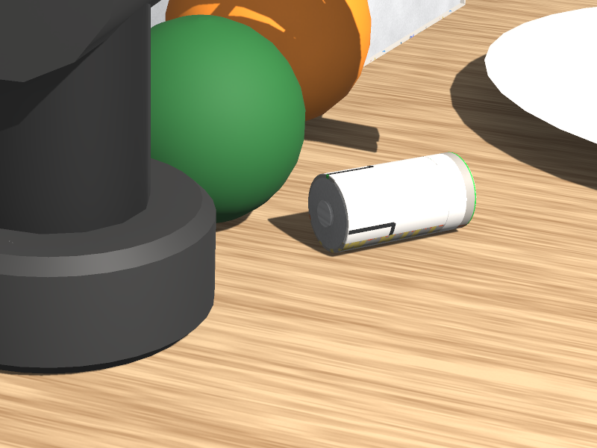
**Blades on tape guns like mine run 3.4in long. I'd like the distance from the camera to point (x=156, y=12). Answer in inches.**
27.7in

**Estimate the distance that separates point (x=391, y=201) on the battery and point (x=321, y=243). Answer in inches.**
1.1in

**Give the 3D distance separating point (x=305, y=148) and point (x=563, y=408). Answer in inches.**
8.1in

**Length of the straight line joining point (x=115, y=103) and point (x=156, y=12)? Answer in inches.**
11.4in

